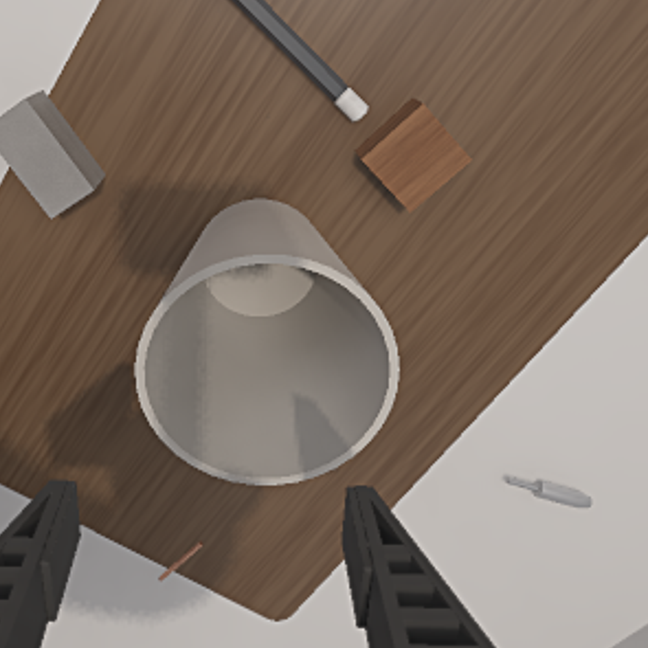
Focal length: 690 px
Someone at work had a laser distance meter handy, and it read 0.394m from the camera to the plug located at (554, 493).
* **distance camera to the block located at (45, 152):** 0.267m
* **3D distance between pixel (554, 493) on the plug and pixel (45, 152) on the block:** 0.309m
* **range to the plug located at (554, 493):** 0.394m
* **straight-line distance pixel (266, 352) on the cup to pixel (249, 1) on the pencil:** 0.148m
